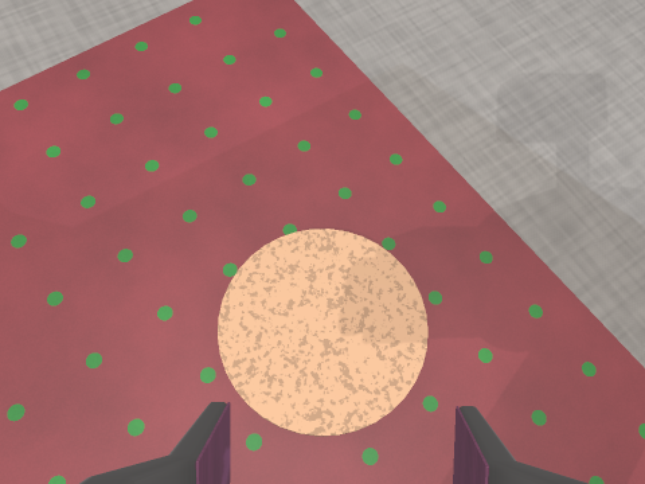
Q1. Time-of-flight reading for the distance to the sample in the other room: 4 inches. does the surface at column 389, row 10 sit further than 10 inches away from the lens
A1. Yes

